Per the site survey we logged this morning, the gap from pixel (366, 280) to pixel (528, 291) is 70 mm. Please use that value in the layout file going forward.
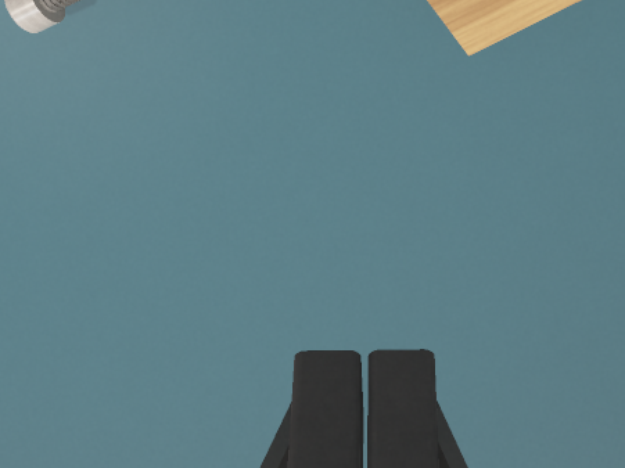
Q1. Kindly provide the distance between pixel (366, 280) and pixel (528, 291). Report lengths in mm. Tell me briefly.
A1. Based on your figure, 70 mm.

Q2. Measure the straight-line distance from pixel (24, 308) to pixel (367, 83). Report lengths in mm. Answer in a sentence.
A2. It comes to 193 mm.

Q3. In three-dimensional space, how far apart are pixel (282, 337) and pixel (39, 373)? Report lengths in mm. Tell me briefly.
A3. Straight line: 116 mm.

